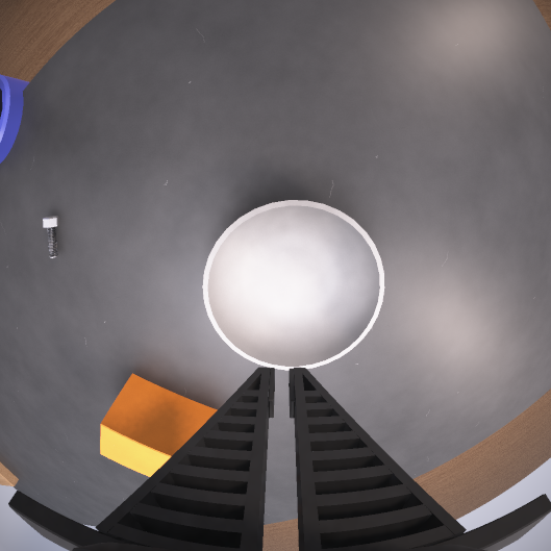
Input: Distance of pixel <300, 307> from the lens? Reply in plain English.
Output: The camera depth at pixel <300, 307> is 19.4 centimetres.
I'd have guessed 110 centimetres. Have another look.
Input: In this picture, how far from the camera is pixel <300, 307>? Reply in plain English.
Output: Pixel <300, 307> is at a depth of 19.4 centimetres.
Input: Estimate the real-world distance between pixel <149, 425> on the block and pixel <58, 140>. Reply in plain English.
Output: Between pixel <149, 425> on the block and pixel <58, 140>, the distance is 23.5 centimetres.
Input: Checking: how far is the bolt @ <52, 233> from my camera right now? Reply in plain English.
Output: The distance from the camera to the bolt @ <52, 233> is 17.1 centimetres.
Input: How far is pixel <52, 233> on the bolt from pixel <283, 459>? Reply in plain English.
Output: In the real scene, pixel <52, 233> on the bolt and pixel <283, 459> are separated by 30.9 centimetres, point to point.
